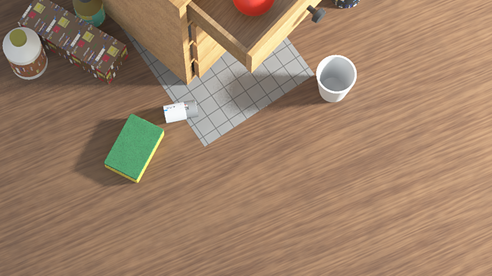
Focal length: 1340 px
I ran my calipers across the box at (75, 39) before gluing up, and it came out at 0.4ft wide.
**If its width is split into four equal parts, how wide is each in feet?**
0.1

